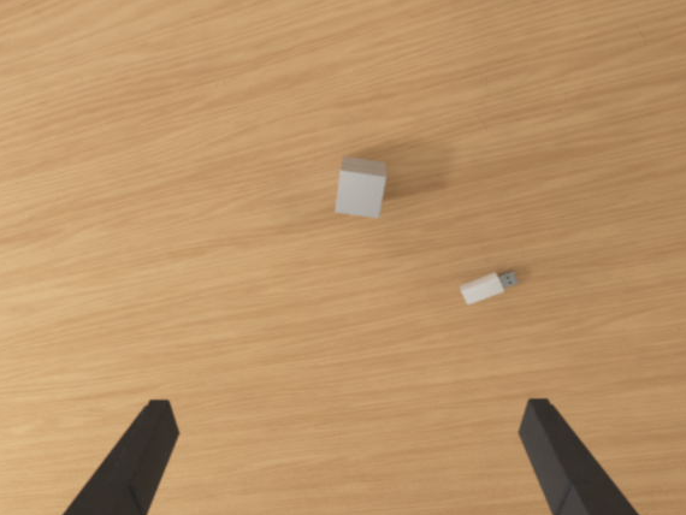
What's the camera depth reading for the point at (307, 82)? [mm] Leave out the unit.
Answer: 267
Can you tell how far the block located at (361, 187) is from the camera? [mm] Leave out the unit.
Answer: 269
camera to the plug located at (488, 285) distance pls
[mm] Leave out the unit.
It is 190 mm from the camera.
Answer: 190
